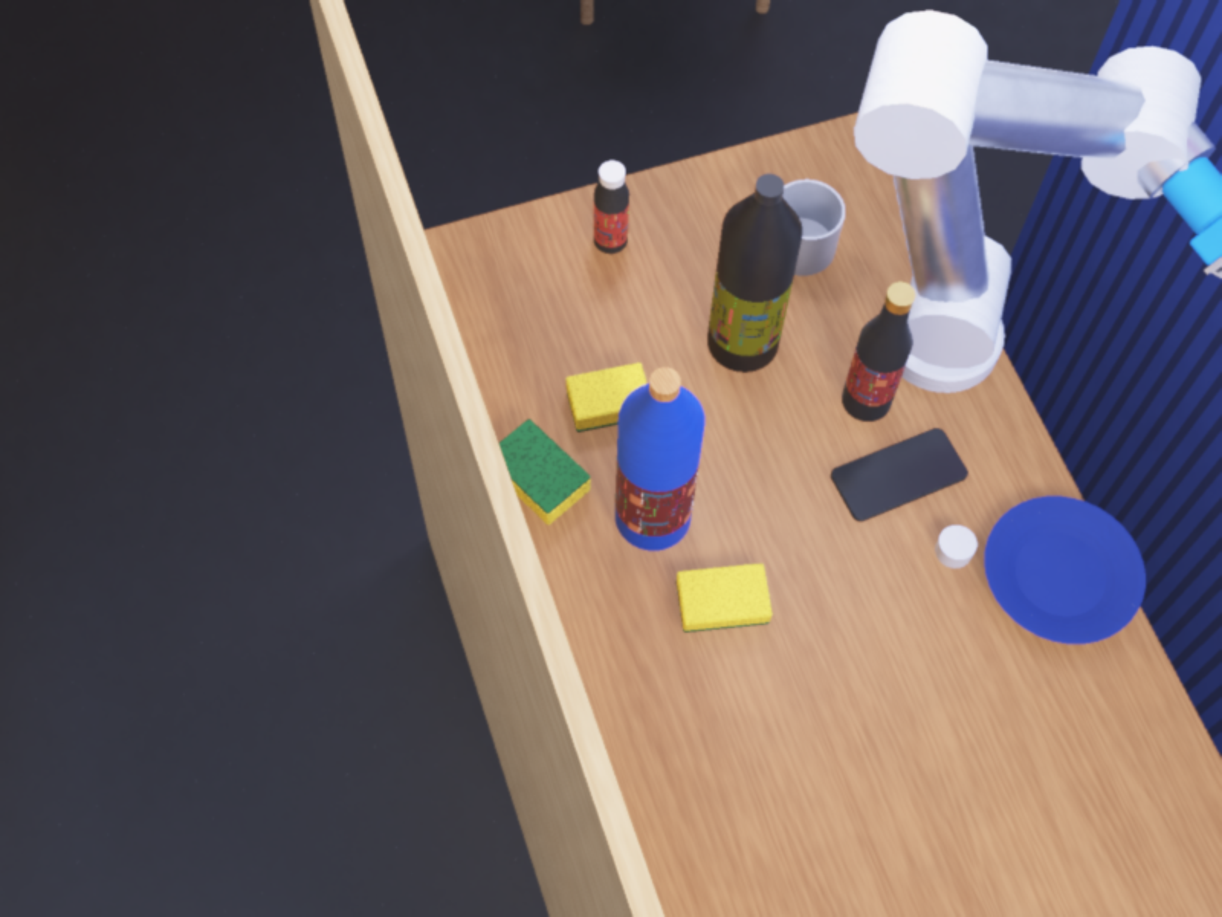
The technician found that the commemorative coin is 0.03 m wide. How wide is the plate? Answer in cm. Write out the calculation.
Depth ~ 173.4 cm
Edges: (1007, 513), (1122, 627)
Apparent span = sqrt((1122 - 1007)**2 + (627 - 513)**2) = 162 px
Focal length ~ 1550 px
True span = depth * apparent span / focal length = 173.4 * 162 / 1550 = 18.1 cm
